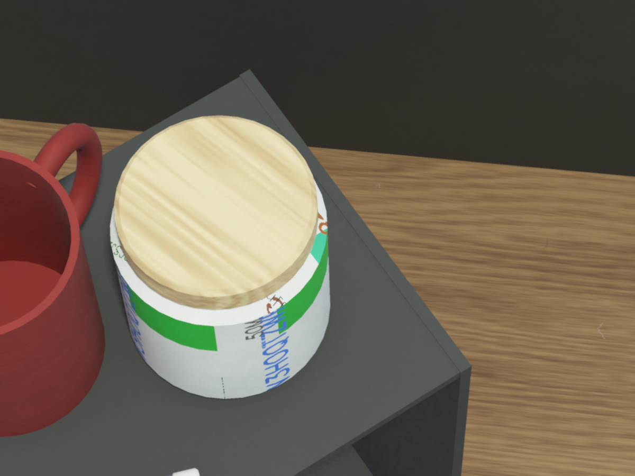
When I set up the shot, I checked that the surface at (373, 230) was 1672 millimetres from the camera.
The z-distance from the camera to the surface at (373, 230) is 1672 millimetres.
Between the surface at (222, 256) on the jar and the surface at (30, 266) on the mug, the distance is 173 millimetres.
